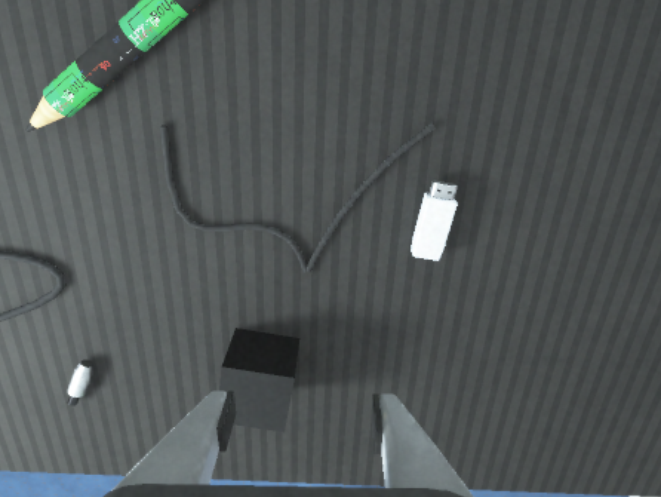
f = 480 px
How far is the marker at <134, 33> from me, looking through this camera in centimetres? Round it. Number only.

20

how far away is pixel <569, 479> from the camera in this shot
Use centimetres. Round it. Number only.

32

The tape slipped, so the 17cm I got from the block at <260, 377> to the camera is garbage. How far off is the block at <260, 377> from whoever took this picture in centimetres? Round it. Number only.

24

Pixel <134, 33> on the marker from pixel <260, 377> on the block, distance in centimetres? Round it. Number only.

16

